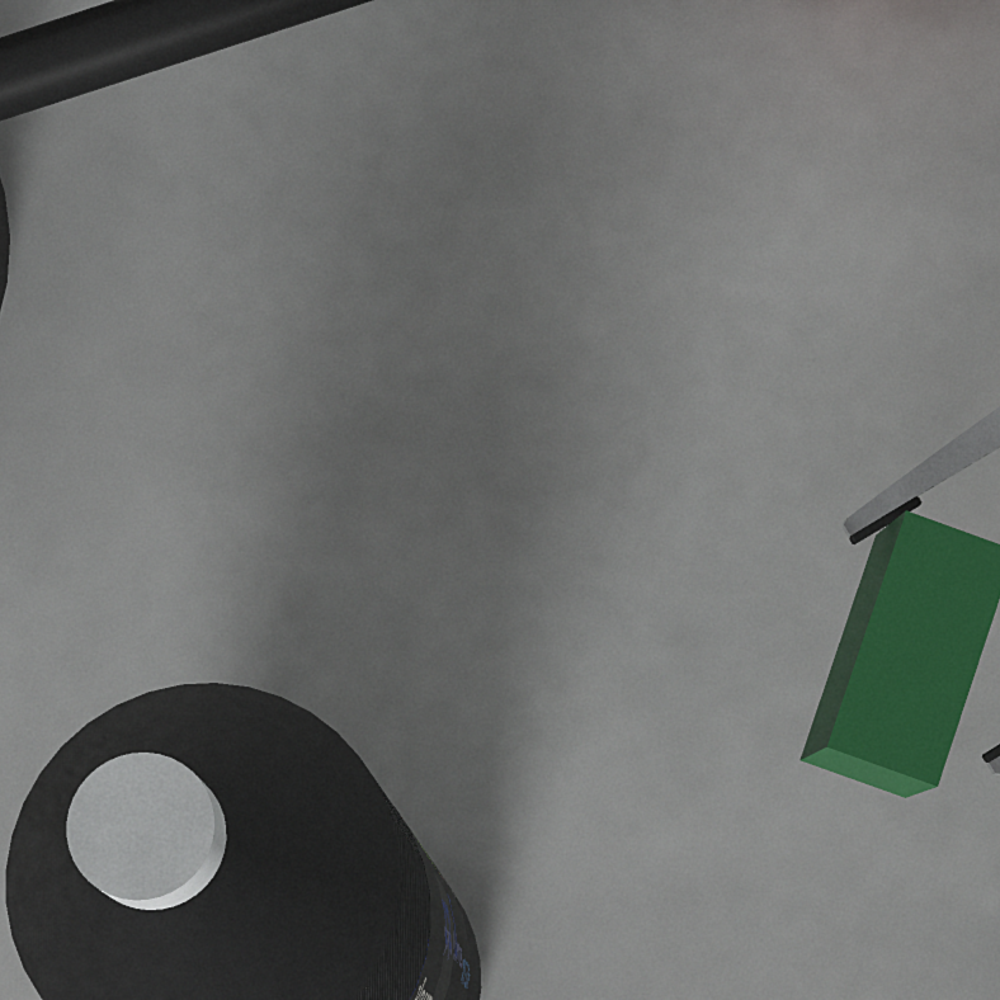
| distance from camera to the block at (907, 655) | 34.9 inches |
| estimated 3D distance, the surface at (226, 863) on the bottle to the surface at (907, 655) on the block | 8.7 inches |
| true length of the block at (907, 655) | 2.7 inches |
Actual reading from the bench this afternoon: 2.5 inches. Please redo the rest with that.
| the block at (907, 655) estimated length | 2.5 inches |
